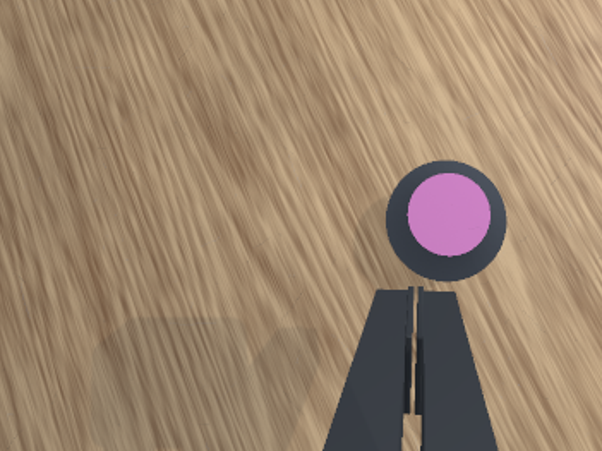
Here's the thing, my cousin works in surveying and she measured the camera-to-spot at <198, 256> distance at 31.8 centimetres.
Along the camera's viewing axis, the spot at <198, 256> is 31.8 centimetres out.
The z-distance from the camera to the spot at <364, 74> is 30 centimetres.
